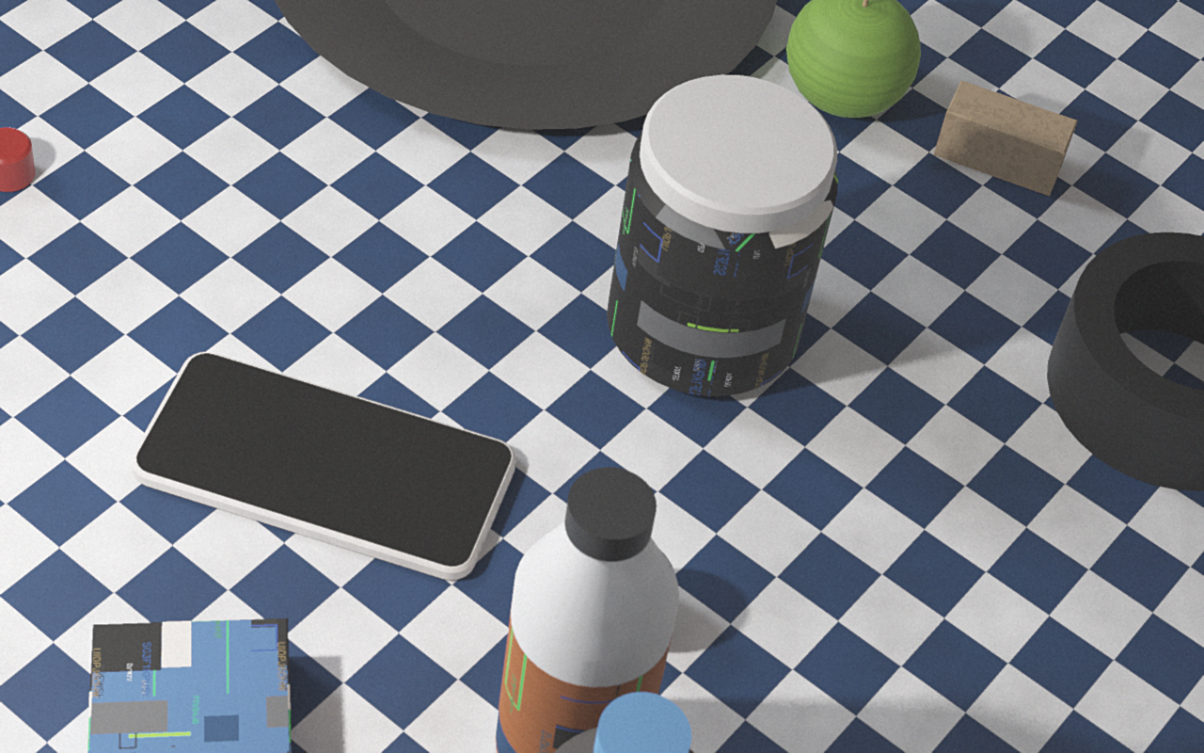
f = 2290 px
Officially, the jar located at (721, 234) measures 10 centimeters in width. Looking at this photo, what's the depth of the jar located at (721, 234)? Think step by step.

Physical span ≈ 10.0 cm (your figure)
Edge pixels: (622, 210), (820, 261)
Span in the image = √((820 − 622)² + (261 − 210)²) = 204 px
Distance from the camera = focal length × physical span ÷ span in the image = 2290 × 10.0 ÷ 204 = 112.3 cm
